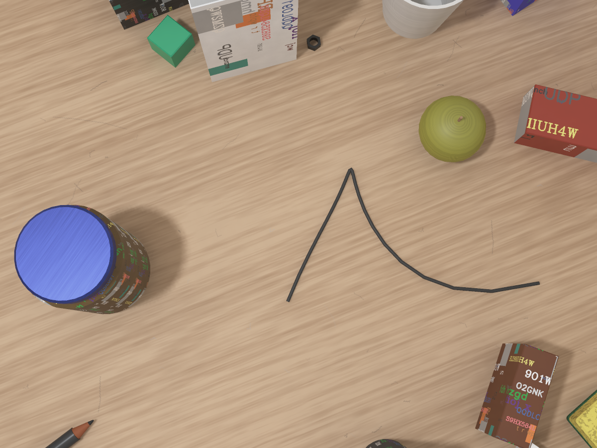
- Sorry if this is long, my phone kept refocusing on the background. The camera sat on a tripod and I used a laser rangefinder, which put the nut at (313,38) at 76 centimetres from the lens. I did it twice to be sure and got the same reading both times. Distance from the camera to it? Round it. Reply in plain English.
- Measured from the camera, the nut at (313,38) is 76 centimetres away.
